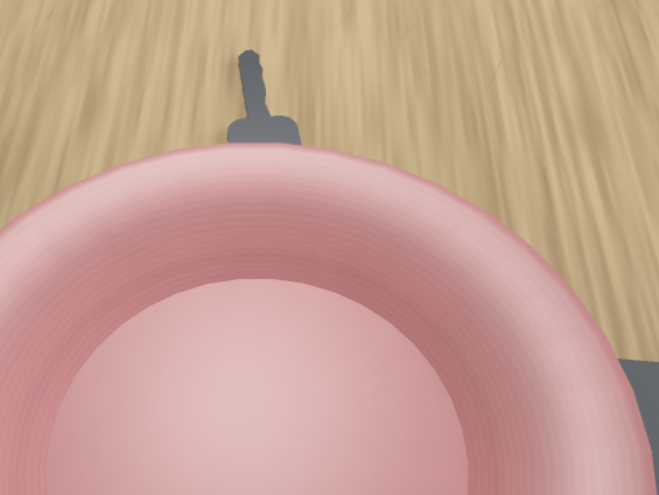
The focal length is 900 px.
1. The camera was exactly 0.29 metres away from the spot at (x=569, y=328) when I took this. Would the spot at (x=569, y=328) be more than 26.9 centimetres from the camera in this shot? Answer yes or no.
Yes
